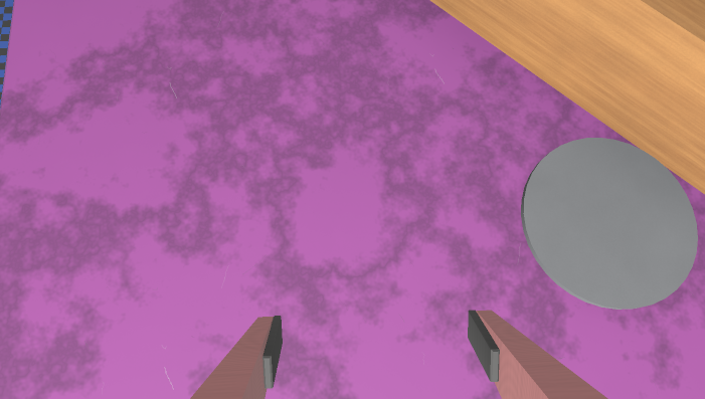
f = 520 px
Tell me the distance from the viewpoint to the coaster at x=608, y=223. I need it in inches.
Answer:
11.4
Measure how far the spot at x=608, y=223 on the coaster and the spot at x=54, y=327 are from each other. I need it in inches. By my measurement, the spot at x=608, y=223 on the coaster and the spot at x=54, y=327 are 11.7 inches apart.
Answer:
11.7
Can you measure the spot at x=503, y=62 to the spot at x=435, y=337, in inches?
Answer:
6.7
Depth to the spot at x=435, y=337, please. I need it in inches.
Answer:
10.6
